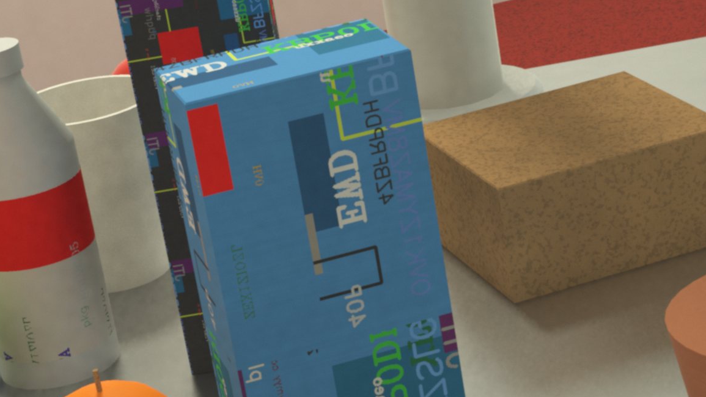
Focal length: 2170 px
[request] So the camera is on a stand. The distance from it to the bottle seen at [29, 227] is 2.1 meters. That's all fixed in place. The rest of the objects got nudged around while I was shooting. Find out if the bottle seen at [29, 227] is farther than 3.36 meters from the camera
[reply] no
